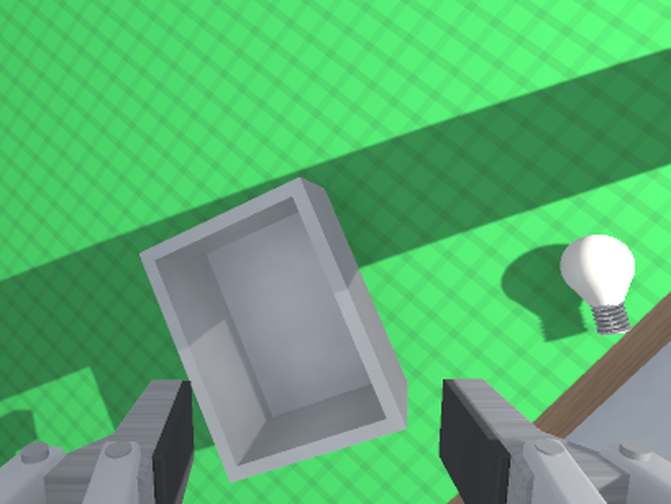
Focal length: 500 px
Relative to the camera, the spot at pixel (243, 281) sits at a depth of 351 mm.
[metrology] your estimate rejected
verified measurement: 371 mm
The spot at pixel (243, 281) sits 371 mm from the camera.
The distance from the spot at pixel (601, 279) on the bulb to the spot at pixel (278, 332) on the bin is 206 mm.
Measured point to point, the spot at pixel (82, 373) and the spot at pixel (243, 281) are 166 mm apart.
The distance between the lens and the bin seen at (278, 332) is 369 mm.
